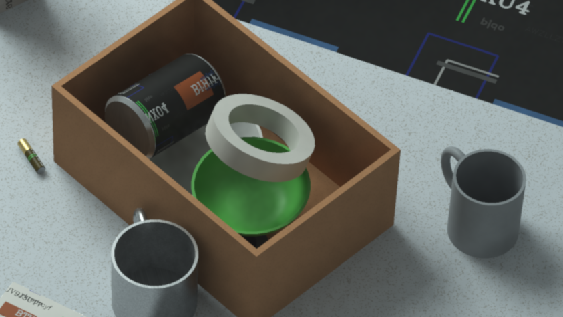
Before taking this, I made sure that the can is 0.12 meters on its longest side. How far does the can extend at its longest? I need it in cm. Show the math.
Real size = 12.0 cm (as stated)
No estimate is needed, so the answer is 12.0 cm.
